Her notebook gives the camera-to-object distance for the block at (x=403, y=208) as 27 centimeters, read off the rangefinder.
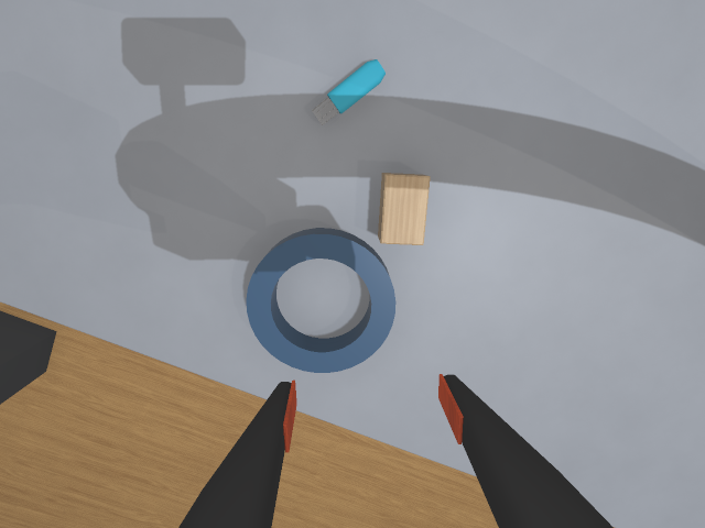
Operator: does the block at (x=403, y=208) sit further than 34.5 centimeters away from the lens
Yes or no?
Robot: No
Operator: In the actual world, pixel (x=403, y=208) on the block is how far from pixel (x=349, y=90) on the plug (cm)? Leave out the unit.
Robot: 8.9
